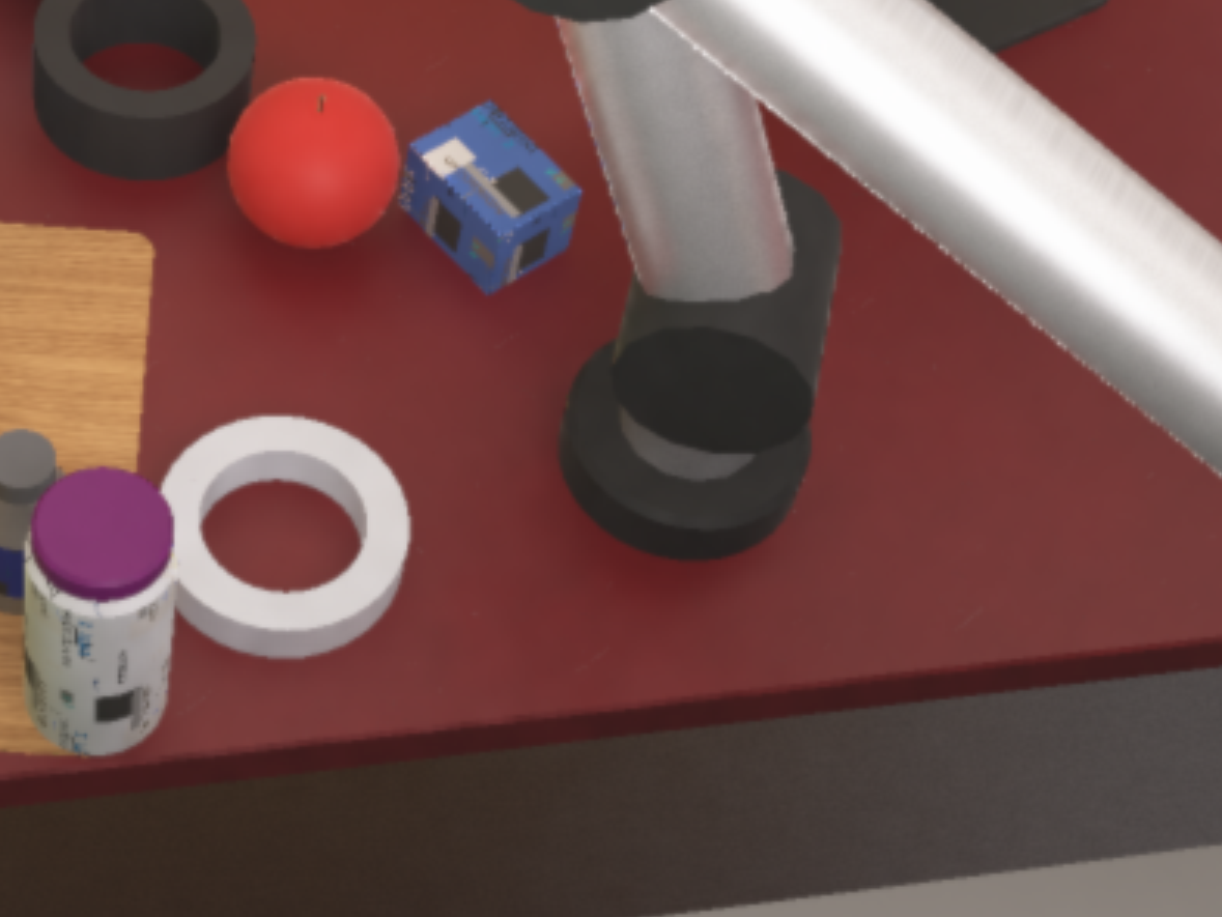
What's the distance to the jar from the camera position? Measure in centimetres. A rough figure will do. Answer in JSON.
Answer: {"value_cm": 110}
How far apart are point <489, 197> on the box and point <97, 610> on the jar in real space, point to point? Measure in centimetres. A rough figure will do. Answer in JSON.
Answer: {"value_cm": 34}
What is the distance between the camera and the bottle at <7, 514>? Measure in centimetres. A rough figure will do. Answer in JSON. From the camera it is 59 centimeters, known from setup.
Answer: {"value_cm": 59}
